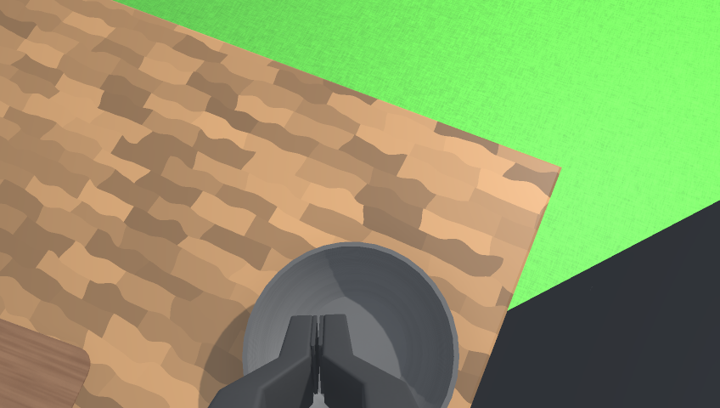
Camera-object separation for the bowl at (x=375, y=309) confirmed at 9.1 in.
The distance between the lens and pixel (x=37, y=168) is 11.1 in.
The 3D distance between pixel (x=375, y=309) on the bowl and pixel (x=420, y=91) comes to 35.4 in.
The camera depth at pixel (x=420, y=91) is 41.7 in.
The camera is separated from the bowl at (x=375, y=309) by 9.1 in.
